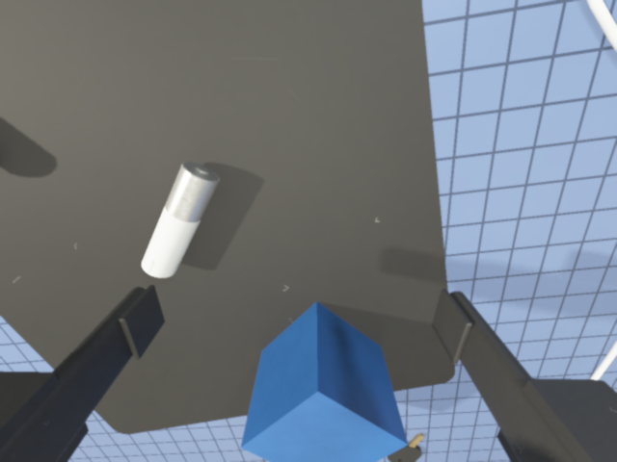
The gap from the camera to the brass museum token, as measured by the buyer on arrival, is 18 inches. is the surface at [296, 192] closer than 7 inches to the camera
Yep.
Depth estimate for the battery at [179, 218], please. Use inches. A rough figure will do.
I'd estimate 5 inches.
